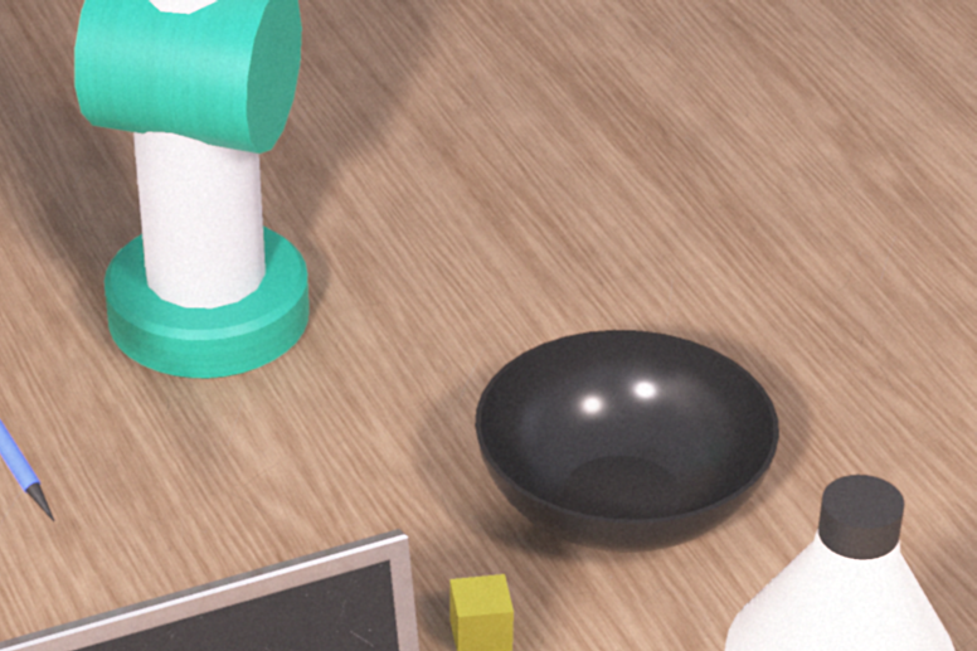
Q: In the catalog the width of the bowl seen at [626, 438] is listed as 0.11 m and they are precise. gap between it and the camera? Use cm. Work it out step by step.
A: True size = 11.0 cm (given)
Edge pixels: (479, 441), (777, 441)
Apparent size = 777 - 479 = 298 px
Focal length ≈ 2690 px
Depth = focal length × true size / apparent size = 2690 × 11.0 / 298 = 99.3 cm
